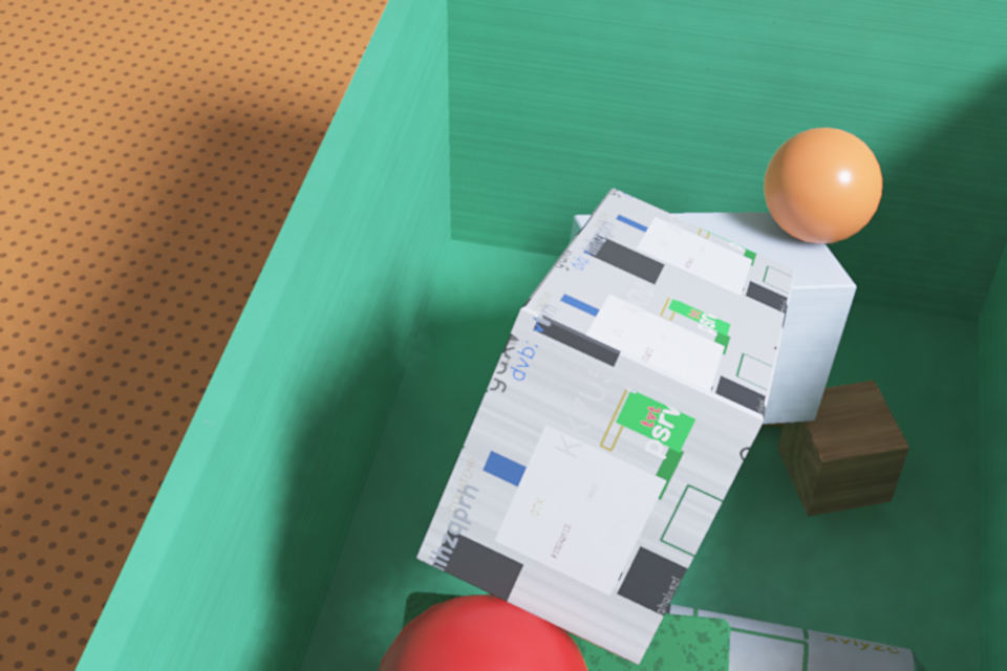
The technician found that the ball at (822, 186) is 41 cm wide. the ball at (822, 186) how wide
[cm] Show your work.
41 cm can't be right, so I'll go by the picture.
Distance from the camera ≈ 54.4 cm
Edge pixels: (765, 185), (880, 185)
Apparent span = 880 - 765 = 115 px
Focal length ≈ 1490 px
True span = distance from the camera * apparent span / focal length = 54.4 * 115 / 1490 = 4.2 cm
